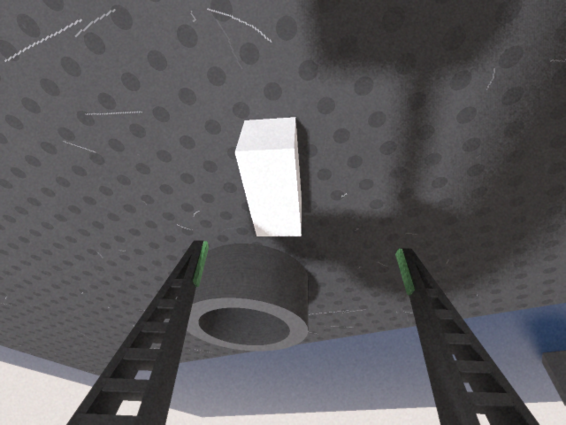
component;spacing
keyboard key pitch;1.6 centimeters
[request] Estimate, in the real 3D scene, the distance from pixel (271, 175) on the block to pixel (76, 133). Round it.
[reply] 12 centimeters
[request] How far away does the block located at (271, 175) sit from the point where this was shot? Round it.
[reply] 14 centimeters
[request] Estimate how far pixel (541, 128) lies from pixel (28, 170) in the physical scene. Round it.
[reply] 31 centimeters
